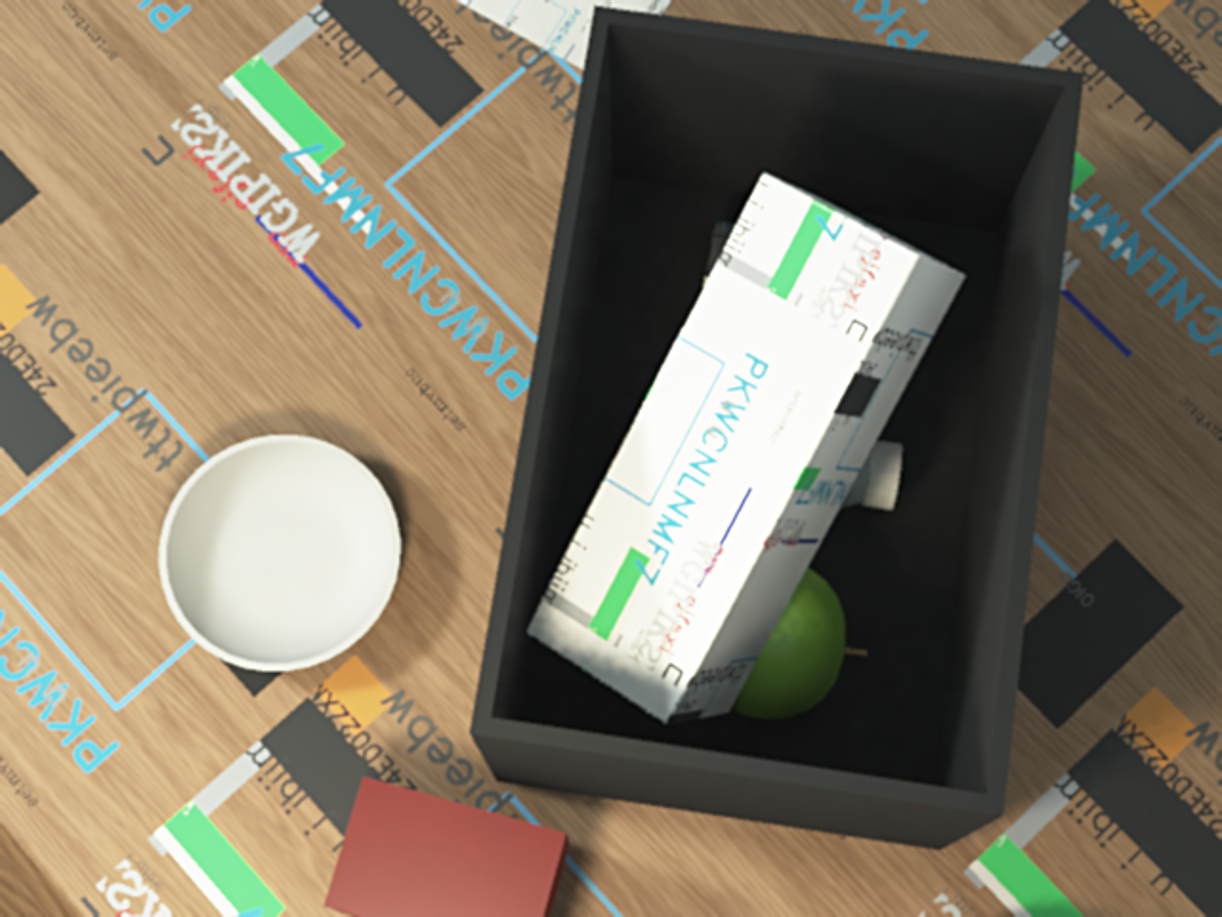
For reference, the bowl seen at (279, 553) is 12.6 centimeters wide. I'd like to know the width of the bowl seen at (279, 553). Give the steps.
True span ≈ 12.6 cm (your figure)
There's nothing to calculate: the width is 12.6 cm.
